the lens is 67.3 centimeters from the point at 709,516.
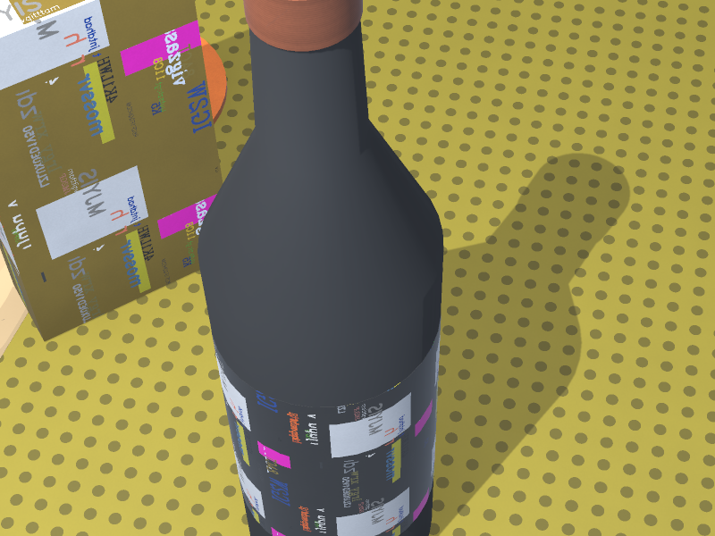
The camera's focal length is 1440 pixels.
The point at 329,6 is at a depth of 39.5 centimeters.
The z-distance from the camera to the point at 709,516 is 67.3 centimeters.
